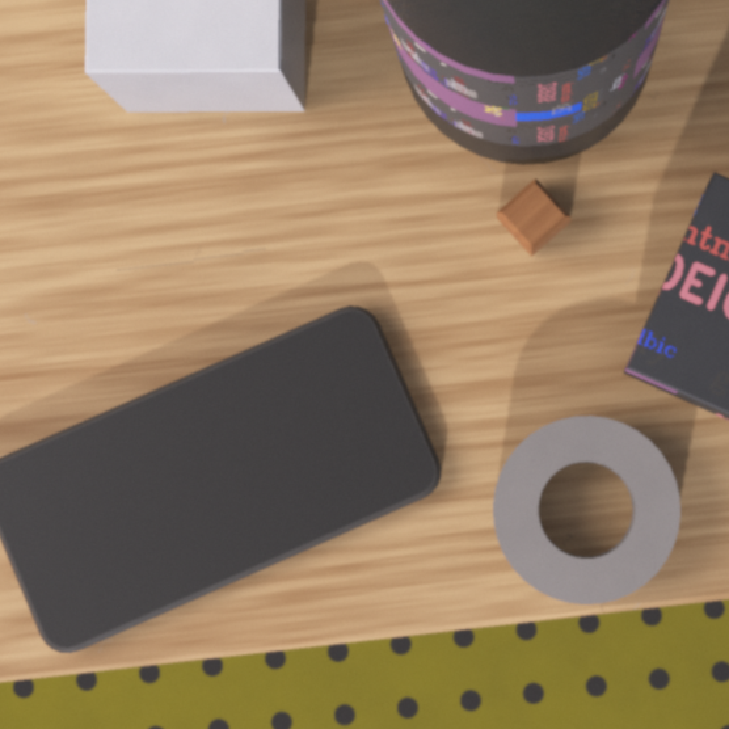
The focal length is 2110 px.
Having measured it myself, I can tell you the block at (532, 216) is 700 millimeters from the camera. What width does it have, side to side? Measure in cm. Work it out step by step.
Depth ≈ 70.0 cm (your figure)
Edge pixels: (512, 235), (553, 199)
Span in pixels = sqrt((553 - 512)^2 + (235 - 199)^2) = 55 px
Physical span = depth * span in pixels / focal length = 70.0 * 55 / 2110 = 1.8 cm
